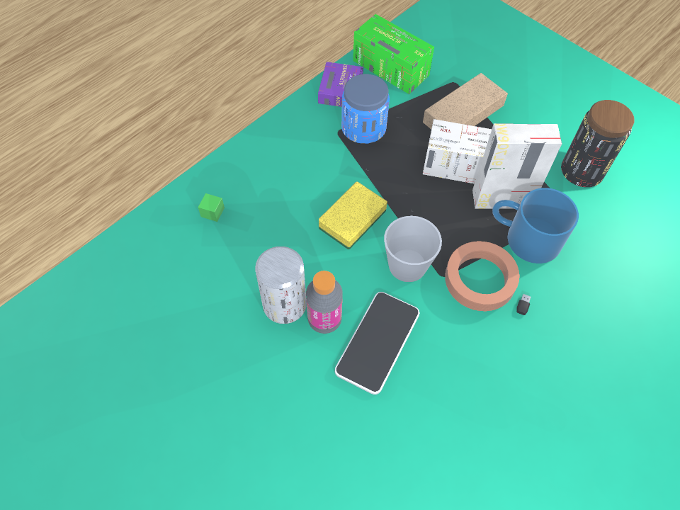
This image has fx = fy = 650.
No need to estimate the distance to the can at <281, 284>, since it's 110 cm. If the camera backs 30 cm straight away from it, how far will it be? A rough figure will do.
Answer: 140 cm.
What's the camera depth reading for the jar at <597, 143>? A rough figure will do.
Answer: 128 cm.
